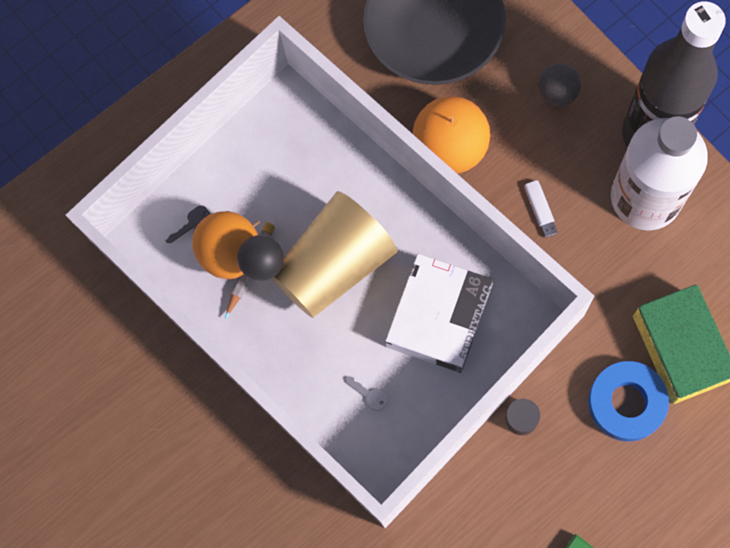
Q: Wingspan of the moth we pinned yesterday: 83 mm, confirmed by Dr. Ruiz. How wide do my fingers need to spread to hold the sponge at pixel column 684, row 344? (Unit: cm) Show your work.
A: Depth ≈ 108.0 cm
Edges: (652, 358), (718, 329)
Size in pixels = √((718 - 652)² + (358 - 329)²) = 72 px
Focal length ≈ 1230 px
True size = depth · size in pixels / focal length = 108.0 · 72 / 1230 = 6.3 cm
